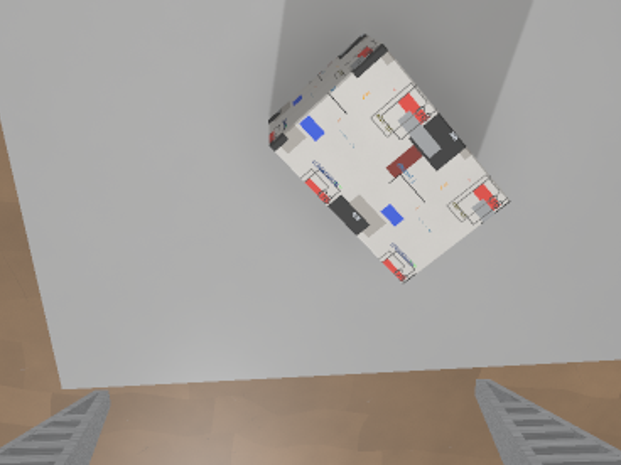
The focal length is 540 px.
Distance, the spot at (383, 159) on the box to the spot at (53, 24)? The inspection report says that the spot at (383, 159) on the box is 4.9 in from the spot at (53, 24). 4.9 in
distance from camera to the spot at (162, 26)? 7.3 in
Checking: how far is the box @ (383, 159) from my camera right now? 6.9 in
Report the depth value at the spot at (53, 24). 7.2 in
